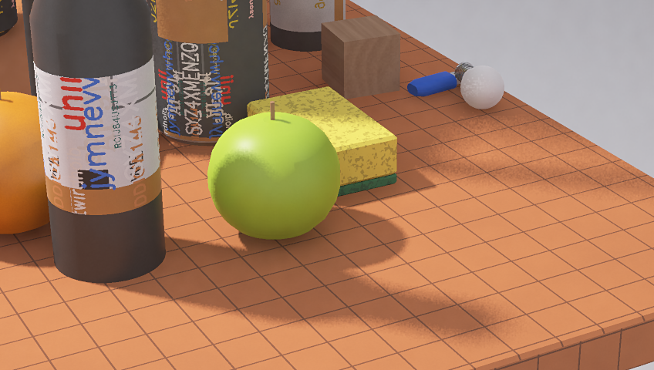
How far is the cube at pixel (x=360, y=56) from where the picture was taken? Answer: approximately 100.5 centimeters
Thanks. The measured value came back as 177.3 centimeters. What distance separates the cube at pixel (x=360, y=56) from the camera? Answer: 177.3 centimeters
